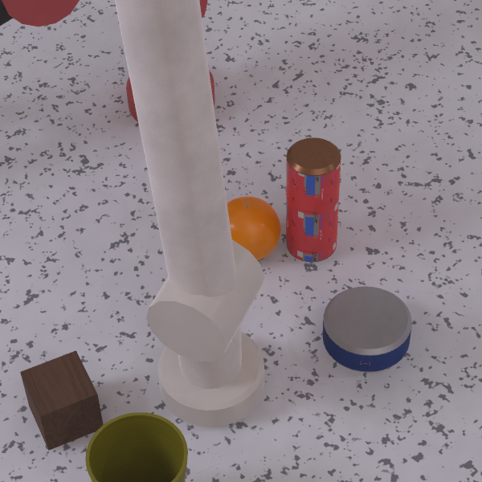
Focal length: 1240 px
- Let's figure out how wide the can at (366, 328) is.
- The can at (366, 328): about 3.3 in.
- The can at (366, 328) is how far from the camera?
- Close to 46.4 in.
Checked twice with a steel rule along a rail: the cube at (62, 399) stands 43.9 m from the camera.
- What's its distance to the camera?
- It looks closer to 43.9 in, so I'd double-check that 43.9 m.
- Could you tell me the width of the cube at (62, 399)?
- roughly 2.4 in
